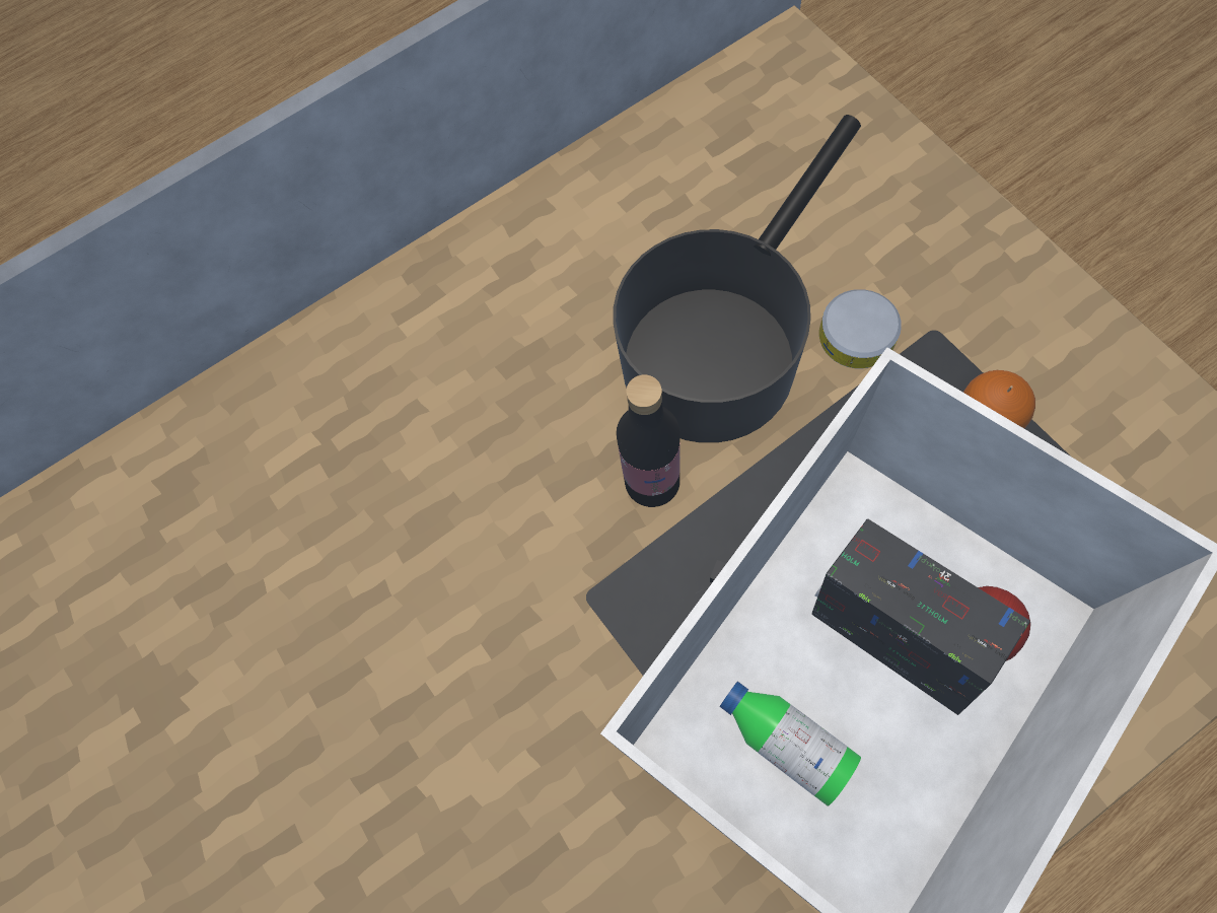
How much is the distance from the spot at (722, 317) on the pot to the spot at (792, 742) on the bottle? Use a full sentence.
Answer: Between the spot at (722, 317) on the pot and the spot at (792, 742) on the bottle, the distance is 0.475m.
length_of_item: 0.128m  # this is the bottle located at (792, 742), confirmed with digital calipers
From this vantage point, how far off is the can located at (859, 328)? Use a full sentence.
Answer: The camera is separated from the can located at (859, 328) by 0.994m.
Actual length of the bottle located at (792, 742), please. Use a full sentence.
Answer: Along its longest axis, the bottle located at (792, 742) measures 0.128m.
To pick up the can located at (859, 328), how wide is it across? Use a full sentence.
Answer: The width across the can located at (859, 328) works out to 0.082m.
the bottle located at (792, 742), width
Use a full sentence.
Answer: The span of the bottle located at (792, 742) from edge to edge is 0.052m.
